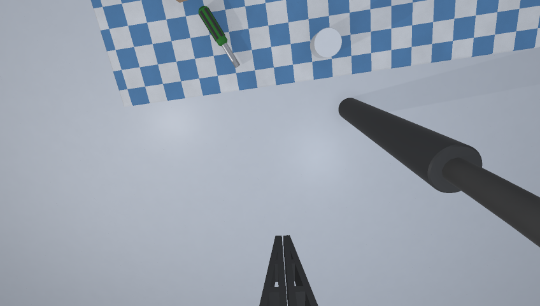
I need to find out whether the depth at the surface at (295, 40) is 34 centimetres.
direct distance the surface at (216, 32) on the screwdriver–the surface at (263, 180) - 87.5 centimetres
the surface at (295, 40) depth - 40.4 centimetres
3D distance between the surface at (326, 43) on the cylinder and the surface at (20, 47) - 131.3 centimetres
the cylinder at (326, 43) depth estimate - 35.8 centimetres
